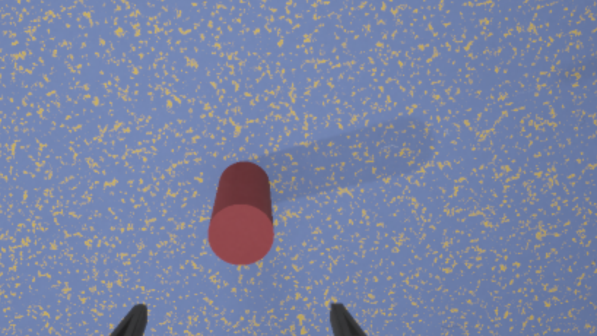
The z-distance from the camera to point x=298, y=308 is 36.1 centimetres.
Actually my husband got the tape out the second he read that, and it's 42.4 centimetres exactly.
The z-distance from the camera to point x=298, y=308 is 42.4 centimetres.
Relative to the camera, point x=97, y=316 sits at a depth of 40.9 centimetres.
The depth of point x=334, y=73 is 36.1 centimetres.
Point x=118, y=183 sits 37.3 centimetres from the camera.
